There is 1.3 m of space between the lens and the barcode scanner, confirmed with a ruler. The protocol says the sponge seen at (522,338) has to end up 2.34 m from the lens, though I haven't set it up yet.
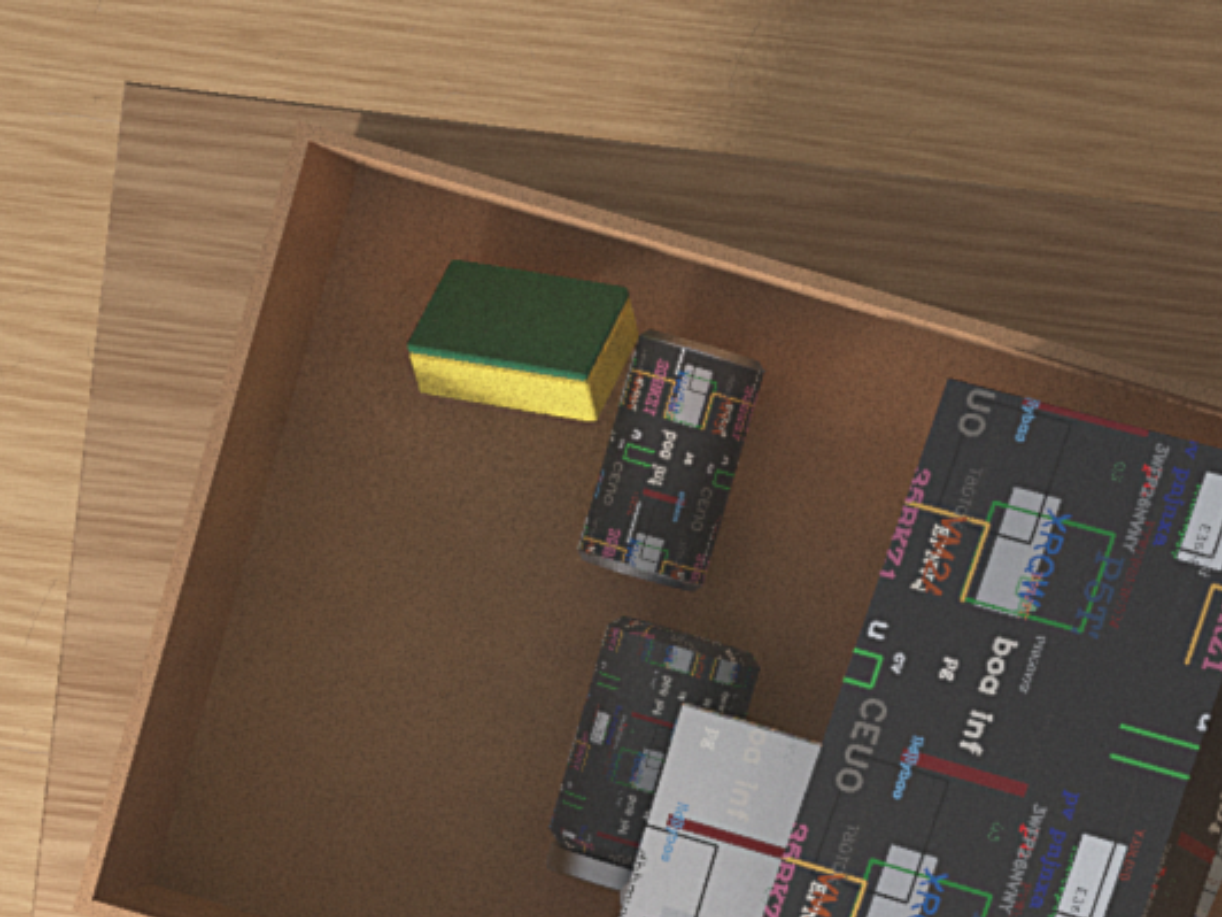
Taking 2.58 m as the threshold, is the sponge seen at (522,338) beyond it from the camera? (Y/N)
Y
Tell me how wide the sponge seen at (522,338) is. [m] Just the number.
0.07
